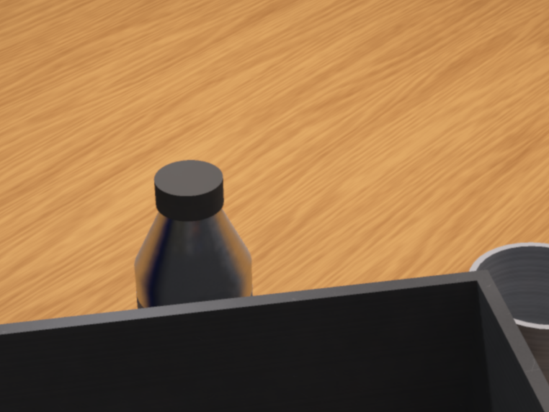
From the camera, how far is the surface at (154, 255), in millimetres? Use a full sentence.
The camera is separated from the surface at (154, 255) by 577 mm.
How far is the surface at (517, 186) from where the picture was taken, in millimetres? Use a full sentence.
Measured from the camera, the surface at (517, 186) is 838 mm away.
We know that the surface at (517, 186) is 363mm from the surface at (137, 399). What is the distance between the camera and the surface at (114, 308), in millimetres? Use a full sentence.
Relative to the camera, the surface at (114, 308) sits at a depth of 724 mm.
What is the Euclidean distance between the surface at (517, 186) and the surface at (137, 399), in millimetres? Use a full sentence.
The straight-line distance between the surface at (517, 186) and the surface at (137, 399) is 363 mm.
